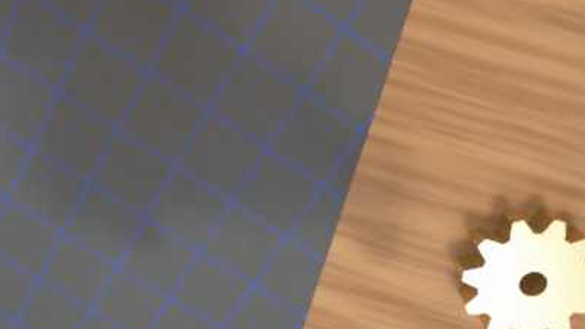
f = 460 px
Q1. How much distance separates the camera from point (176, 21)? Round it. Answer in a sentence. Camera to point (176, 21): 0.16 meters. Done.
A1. The depth is 0.16 meters.

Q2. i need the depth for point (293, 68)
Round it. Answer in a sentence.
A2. The depth is 0.16 meters.

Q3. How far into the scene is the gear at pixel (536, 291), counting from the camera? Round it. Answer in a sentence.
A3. It's 0.16 meters away.

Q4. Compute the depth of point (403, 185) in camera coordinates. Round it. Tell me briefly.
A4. 0.17 meters from the camera.

